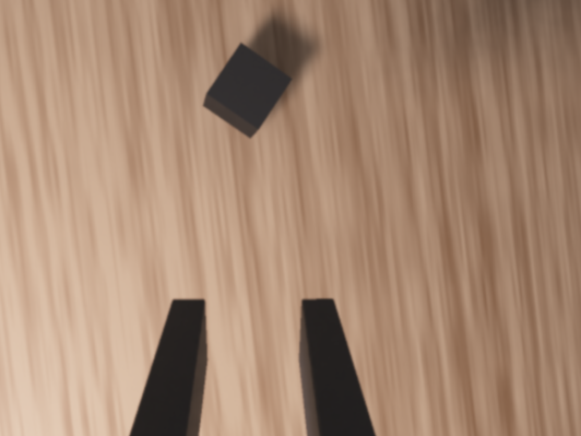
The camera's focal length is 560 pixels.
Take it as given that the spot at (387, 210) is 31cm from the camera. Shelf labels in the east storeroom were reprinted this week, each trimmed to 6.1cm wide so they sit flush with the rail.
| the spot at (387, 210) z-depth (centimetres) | 31 |
